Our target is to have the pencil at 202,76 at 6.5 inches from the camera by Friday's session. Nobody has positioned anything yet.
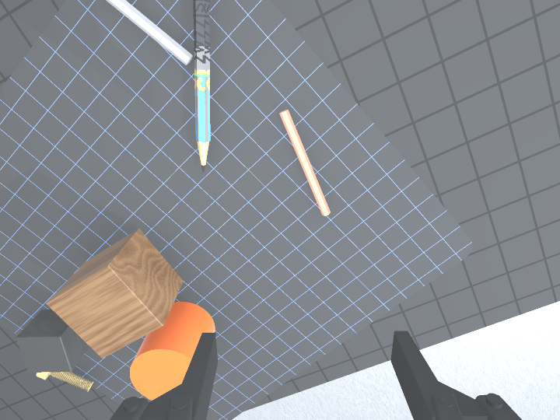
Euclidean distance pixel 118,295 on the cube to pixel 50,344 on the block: 3.2 inches
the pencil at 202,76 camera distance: 8.1 inches
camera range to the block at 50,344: 9.8 inches
